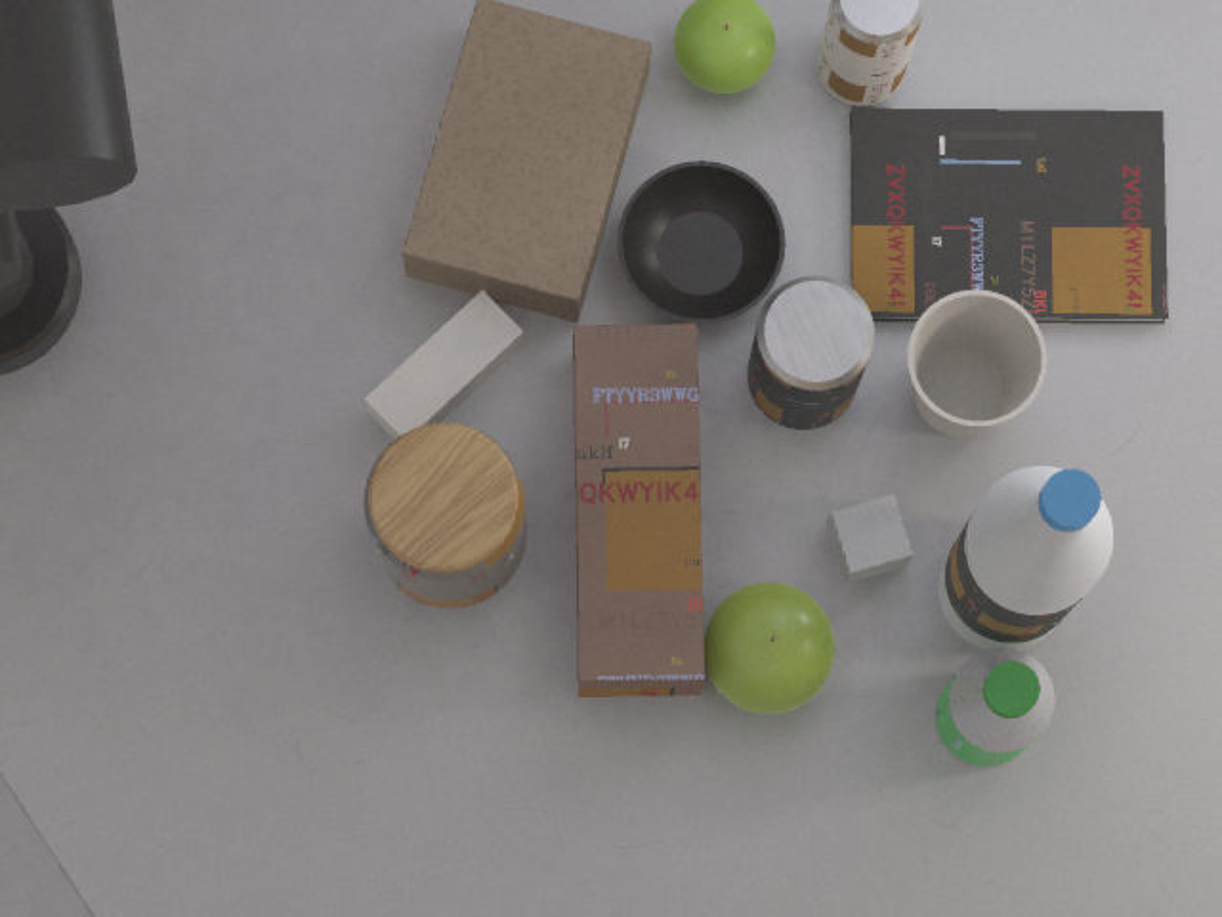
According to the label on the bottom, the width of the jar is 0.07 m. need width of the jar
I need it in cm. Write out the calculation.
True size ≈ 7.0 cm (from the question)
No estimate is needed, so the answer is 7.0 cm.
